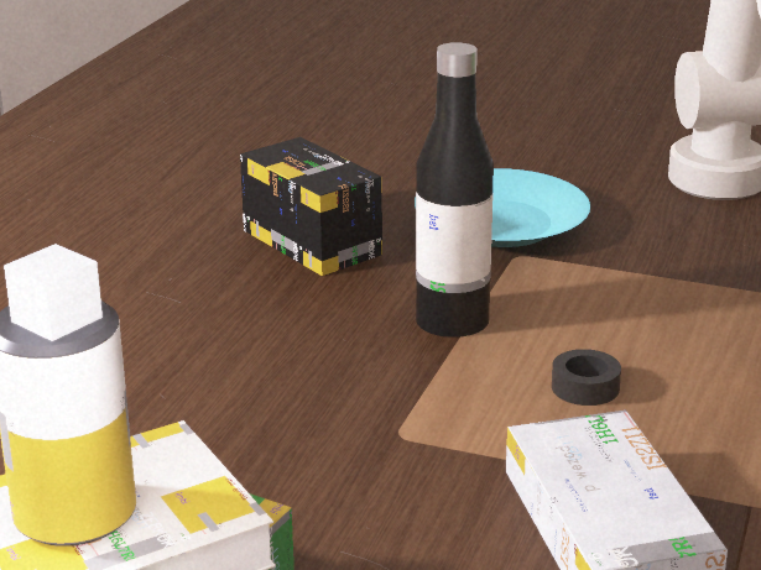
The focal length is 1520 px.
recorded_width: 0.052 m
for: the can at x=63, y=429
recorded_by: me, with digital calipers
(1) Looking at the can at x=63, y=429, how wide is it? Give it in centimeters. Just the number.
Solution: 5.2
